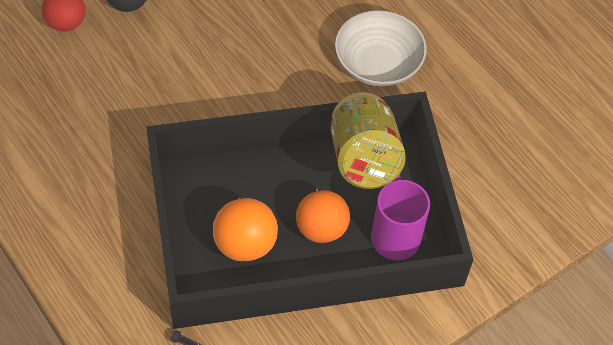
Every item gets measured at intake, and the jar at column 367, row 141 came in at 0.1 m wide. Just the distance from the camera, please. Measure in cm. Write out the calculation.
Real span ≈ 10.0 cm (your figure)
Edge pixels: (334, 147), (399, 133)
Apparent span = √((399 − 334)² + (147 − 133)²) = 66 px
Focal length ≈ 1180 px
Distance from the camera = focal length × real span / apparent span = 1180 × 10.0 / 66 = 178.8 cm
